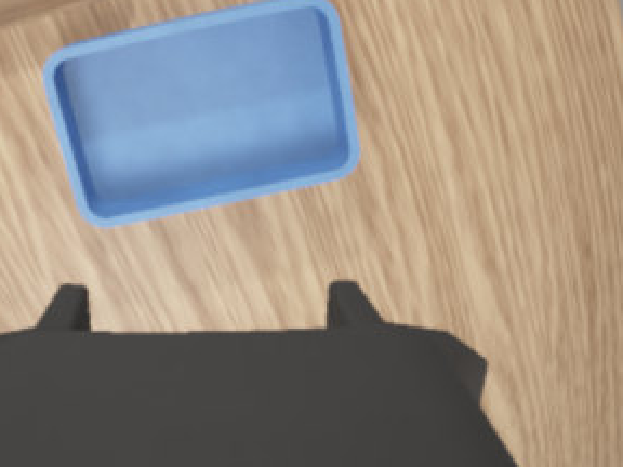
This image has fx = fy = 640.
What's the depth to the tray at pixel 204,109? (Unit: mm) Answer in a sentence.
Seen from the camera, the tray at pixel 204,109 lies at a depth of 441 millimetres.
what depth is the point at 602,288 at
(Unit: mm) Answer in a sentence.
The camera sees the point at 602,288 at a depth of 579 millimetres.
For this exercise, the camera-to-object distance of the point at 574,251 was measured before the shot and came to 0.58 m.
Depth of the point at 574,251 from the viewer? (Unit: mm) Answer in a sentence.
The camera sees the point at 574,251 at a depth of 580 millimetres.
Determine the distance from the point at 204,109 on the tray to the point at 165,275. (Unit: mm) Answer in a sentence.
The point at 204,109 on the tray and the point at 165,275 are 141 millimetres apart.
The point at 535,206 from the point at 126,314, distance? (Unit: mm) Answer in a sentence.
The vector from the point at 535,206 to the point at 126,314 has a length of 366 millimetres.
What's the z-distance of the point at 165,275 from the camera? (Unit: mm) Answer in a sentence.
Measured from the camera, the point at 165,275 is 511 millimetres away.
